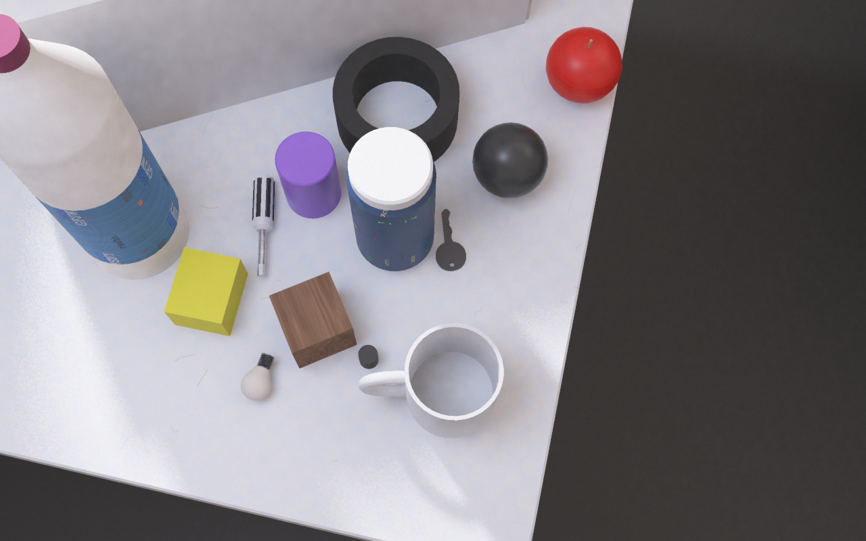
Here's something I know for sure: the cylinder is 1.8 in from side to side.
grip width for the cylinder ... 1.8 in
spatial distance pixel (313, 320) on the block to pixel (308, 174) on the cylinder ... 4.6 in
